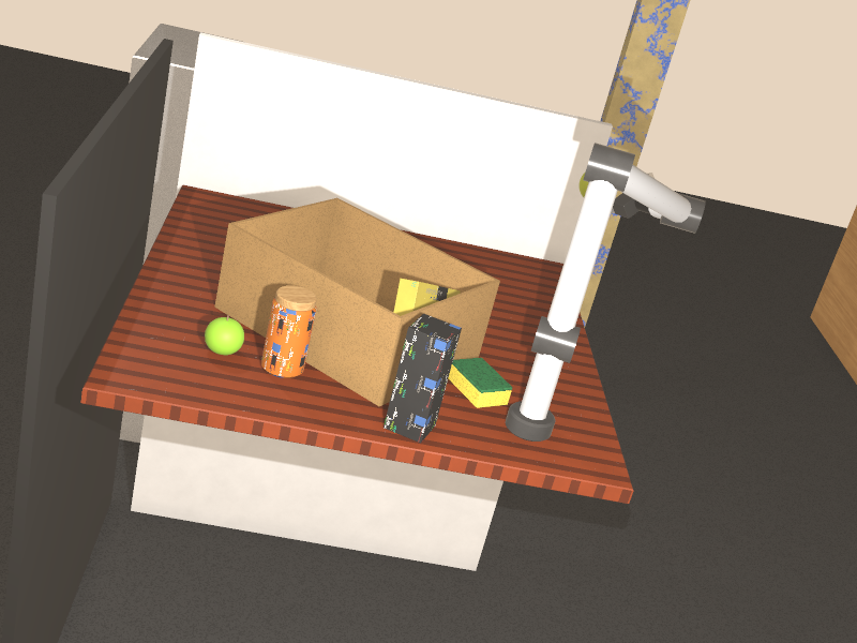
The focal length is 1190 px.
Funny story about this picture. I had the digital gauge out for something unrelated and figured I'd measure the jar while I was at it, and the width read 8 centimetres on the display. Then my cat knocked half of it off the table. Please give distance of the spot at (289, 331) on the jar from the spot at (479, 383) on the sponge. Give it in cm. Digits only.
40
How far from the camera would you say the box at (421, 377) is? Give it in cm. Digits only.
218
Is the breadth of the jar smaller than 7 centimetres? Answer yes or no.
no
